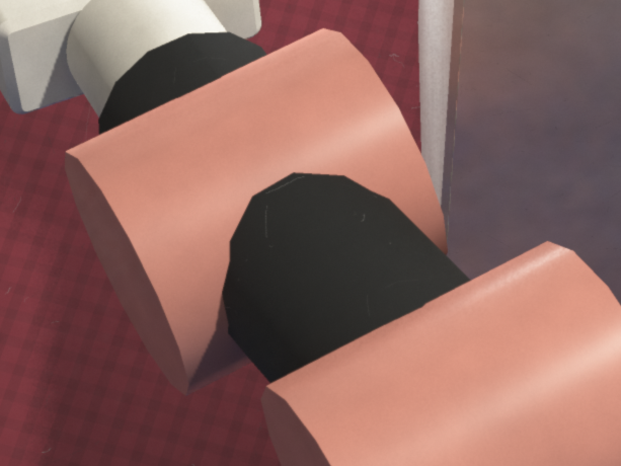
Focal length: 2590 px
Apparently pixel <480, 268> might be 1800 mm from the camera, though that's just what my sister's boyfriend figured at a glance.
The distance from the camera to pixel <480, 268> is 1260 mm.
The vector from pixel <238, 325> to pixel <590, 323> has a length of 154 mm.
